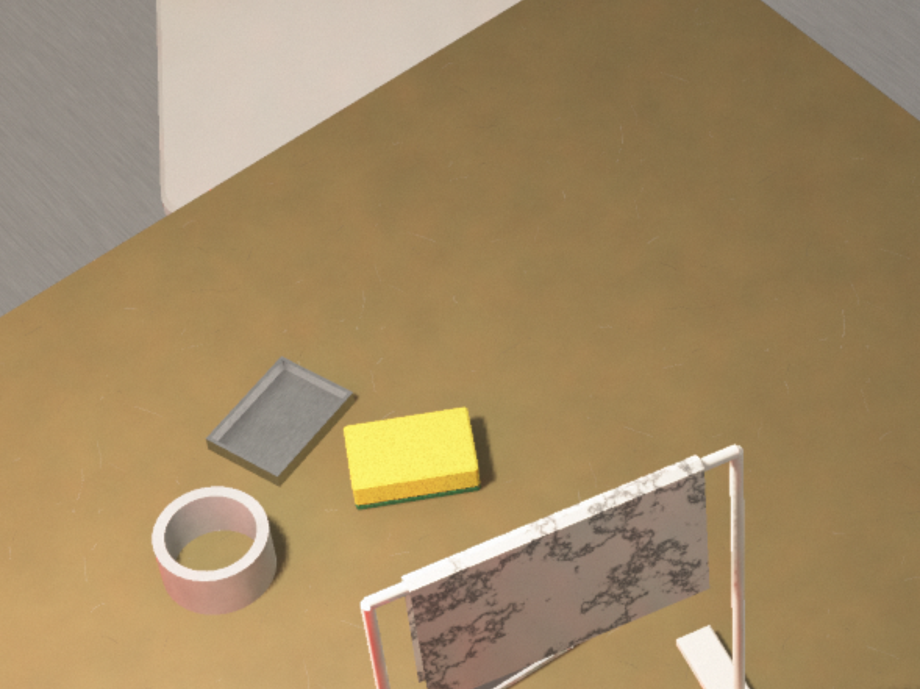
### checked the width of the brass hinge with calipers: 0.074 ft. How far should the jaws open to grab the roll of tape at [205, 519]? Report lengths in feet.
Approximately 0.3 ft.

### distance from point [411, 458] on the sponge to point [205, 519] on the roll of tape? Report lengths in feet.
Approximately 0.6 ft.

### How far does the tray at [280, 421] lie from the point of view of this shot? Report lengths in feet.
Approximately 8 ft.

